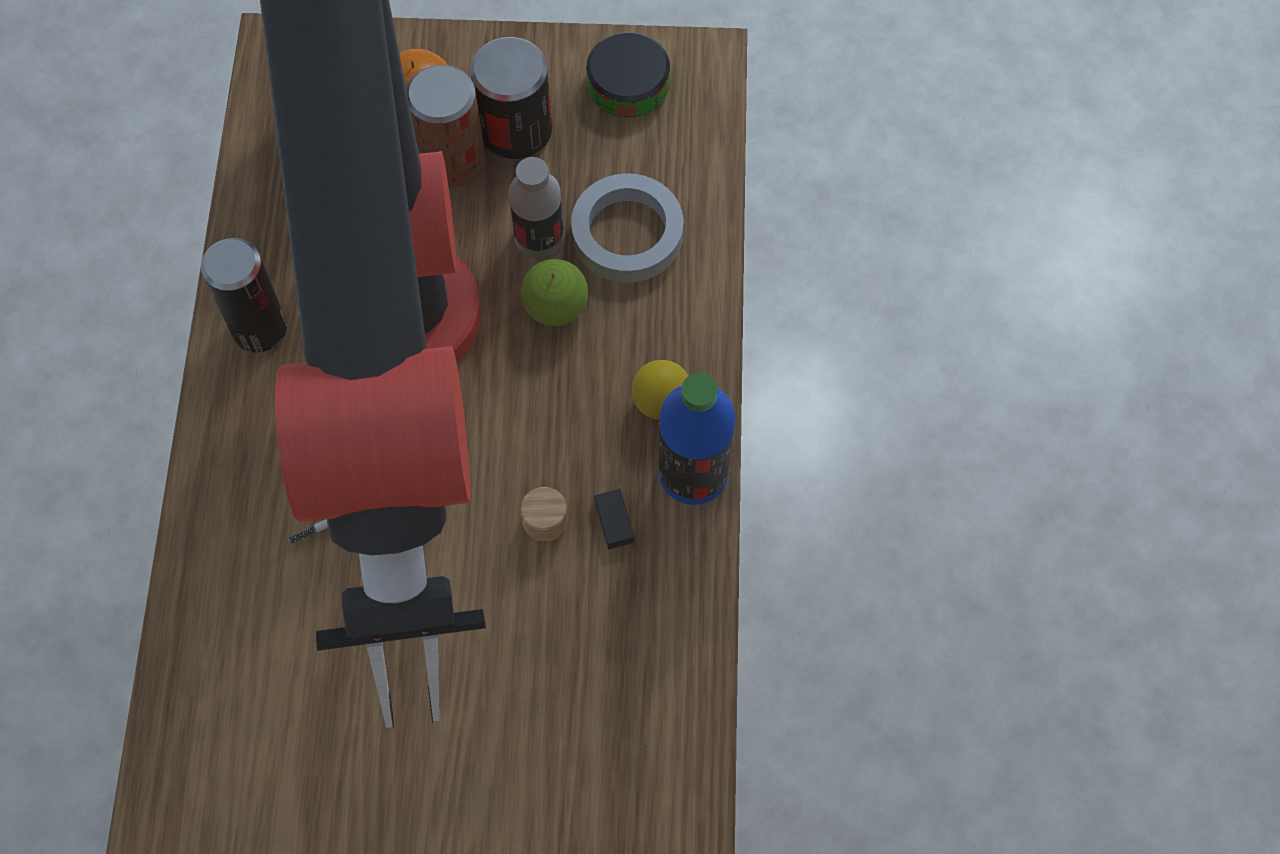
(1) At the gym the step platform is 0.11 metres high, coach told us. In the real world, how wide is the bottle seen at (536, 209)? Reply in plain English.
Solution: 0.05 metres or so.
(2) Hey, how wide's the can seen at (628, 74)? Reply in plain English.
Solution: I'd estimate 0.08 metres.
